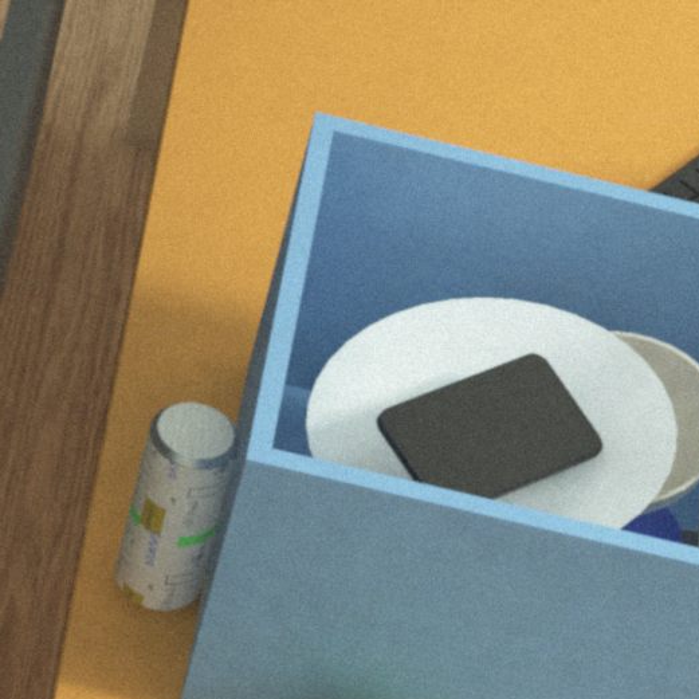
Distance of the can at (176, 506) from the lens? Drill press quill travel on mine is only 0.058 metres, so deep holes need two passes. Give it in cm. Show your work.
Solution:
Actual size ≈ 5.2 cm
Opposite edges: (134, 496), (219, 517)
Size in the image = √((219 - 134)² + (517 - 496)²) = 88 px
Focal length ≈ 4460 px
Distance from the camera = focal length × actual size / size in the image = 4460 × 5.2 / 88 = 263.5 cm
